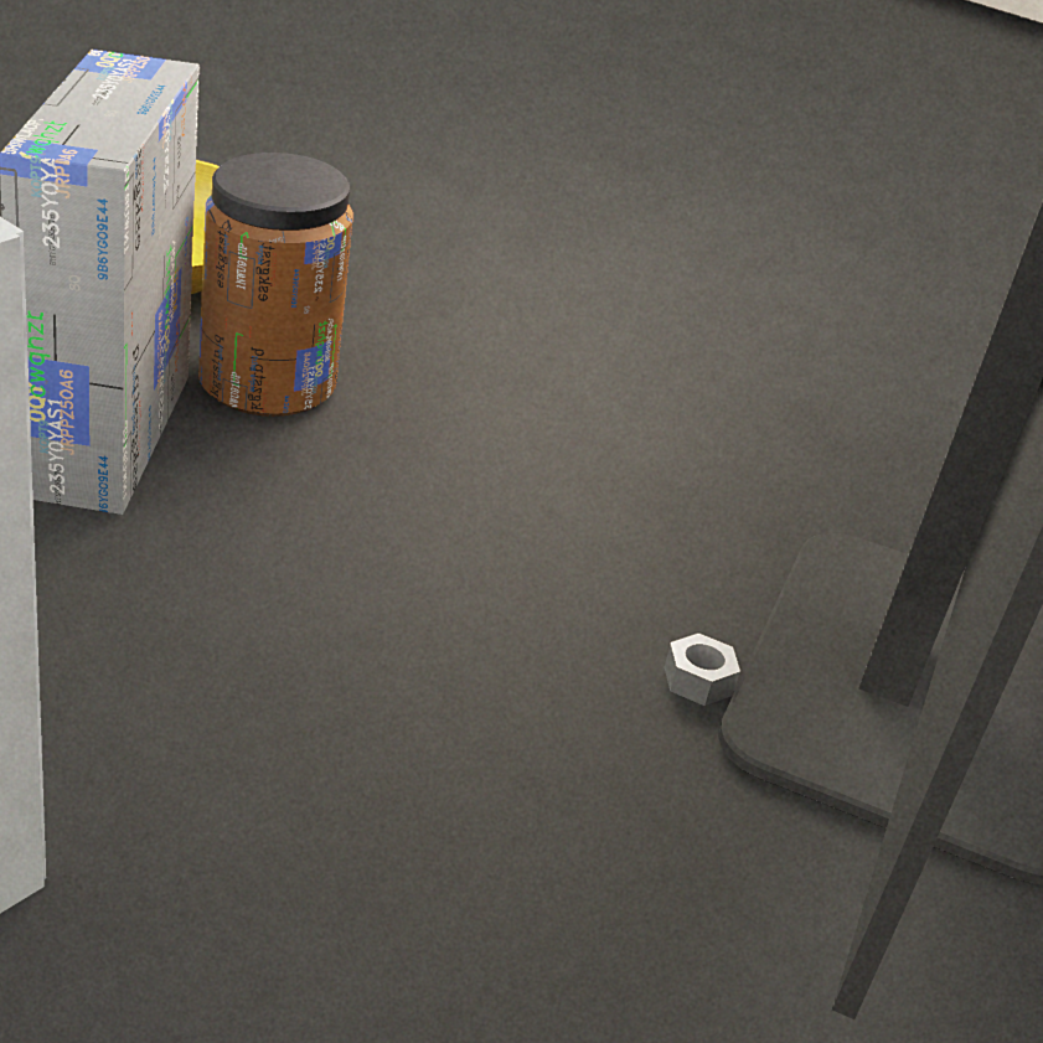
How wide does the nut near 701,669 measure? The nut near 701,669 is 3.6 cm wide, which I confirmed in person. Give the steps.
Real size ≈ 3.6 cm (given)
There's nothing to calculate: the width is 3.6 cm.
